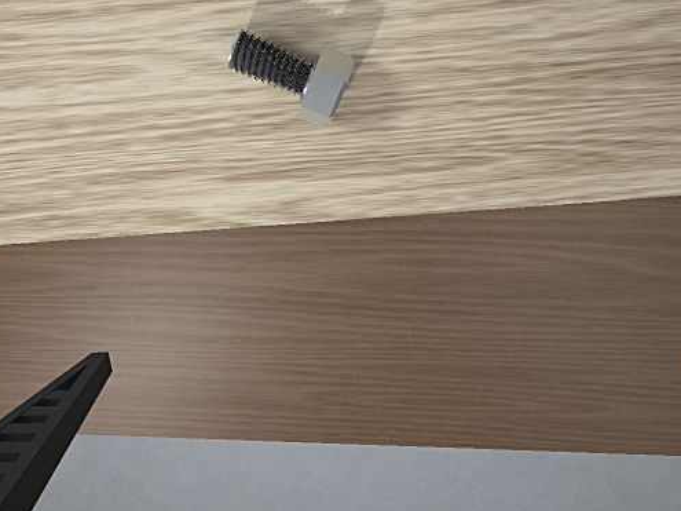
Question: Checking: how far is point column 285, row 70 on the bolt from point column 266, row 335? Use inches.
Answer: 6.5 inches

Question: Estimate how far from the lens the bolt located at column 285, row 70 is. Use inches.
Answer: 9.7 inches

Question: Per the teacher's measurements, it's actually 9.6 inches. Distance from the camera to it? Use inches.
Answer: 9.6 inches

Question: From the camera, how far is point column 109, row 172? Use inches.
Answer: 11.4 inches

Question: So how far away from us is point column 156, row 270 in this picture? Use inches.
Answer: 12.5 inches

